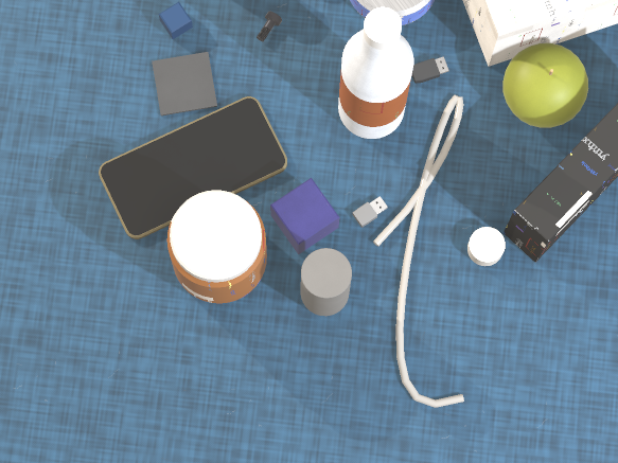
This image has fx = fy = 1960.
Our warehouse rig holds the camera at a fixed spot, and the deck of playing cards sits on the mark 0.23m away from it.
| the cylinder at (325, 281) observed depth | 1.65m. |
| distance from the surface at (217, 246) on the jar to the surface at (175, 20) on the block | 0.24m. |
